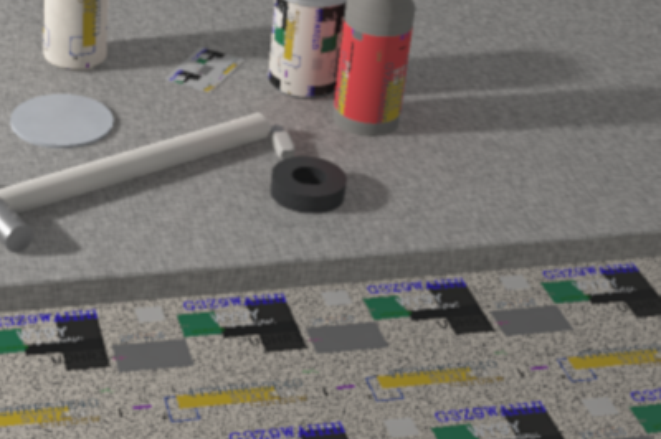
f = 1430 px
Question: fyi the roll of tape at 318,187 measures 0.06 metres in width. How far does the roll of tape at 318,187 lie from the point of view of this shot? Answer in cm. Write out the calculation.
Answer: True size = 6.0 cm (as stated)
Opposite edges: (271, 185), (344, 185)
Size in pixels = 344 - 271 = 73 px
Distance from the camera = focal length * true size / size in pixels = 1430 * 6.0 / 73 = 117.5 cm
